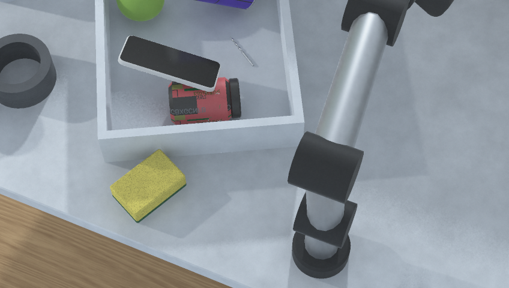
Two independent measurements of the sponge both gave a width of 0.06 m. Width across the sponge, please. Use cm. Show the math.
Real size = 6.0 cm, as given
So the width is 6.0 cm.
